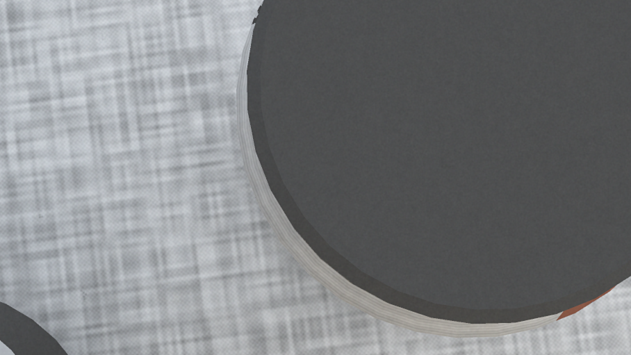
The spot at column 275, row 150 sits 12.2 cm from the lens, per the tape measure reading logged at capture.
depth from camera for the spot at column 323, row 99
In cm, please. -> That's 12.2 cm.
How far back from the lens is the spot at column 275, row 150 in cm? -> The depth is 12.2 cm.
